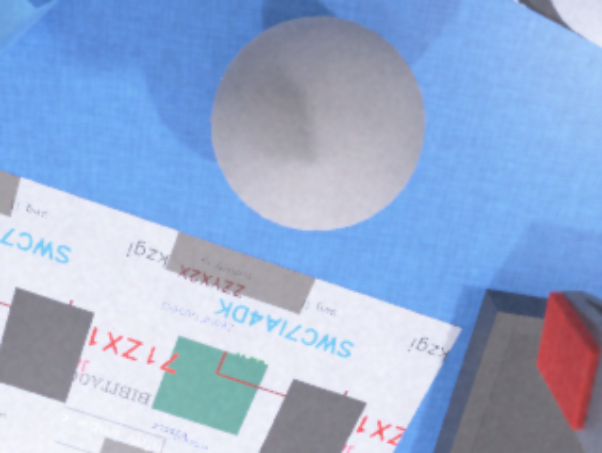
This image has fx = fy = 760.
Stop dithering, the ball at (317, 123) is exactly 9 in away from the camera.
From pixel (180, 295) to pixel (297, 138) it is 5 in.
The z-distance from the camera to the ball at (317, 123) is 9 in.
